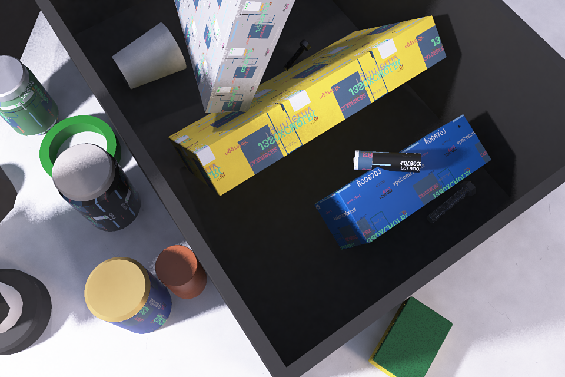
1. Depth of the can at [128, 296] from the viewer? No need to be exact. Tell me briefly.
The depth of the can at [128, 296] is 50 centimeters.
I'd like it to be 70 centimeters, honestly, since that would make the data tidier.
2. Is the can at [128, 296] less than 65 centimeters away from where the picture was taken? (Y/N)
Y
